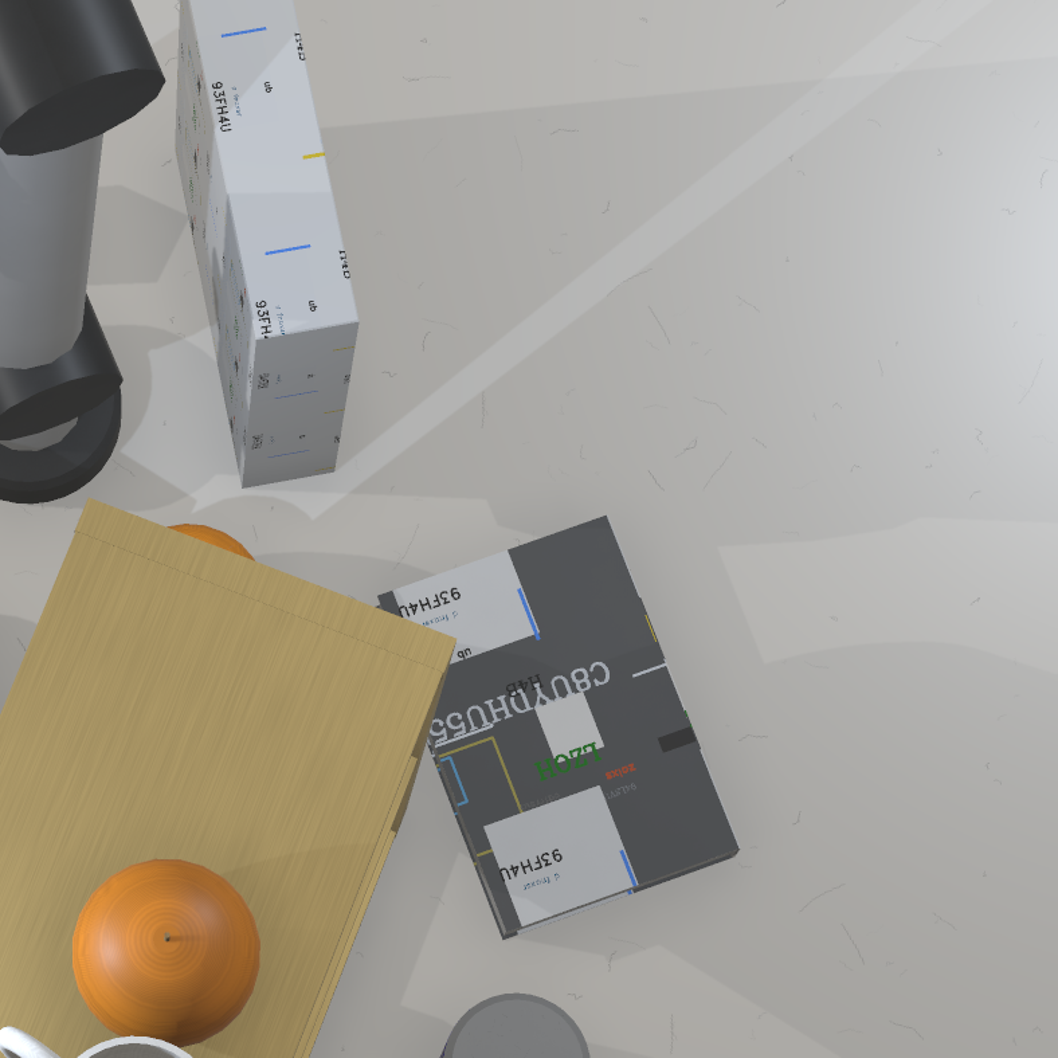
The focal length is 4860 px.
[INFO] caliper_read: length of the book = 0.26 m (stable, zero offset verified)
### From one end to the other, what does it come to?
0.26 m

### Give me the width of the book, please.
roughly 0.18 m

